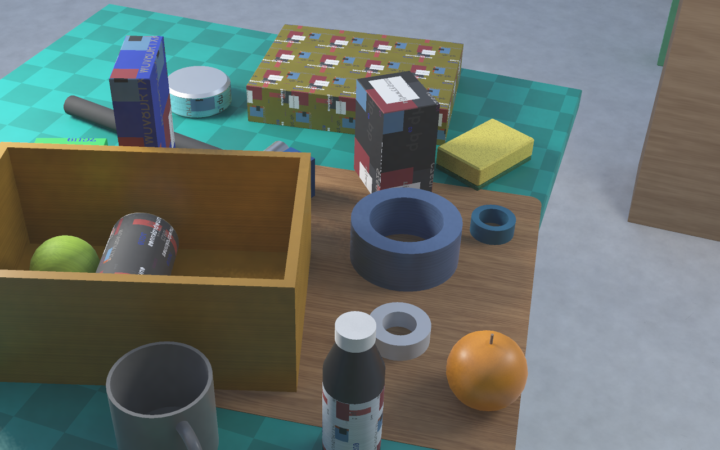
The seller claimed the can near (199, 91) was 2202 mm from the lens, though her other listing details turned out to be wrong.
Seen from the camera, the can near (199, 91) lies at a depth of 1156 mm.
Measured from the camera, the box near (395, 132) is 975 mm away.
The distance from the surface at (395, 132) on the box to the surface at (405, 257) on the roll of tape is 157 mm.
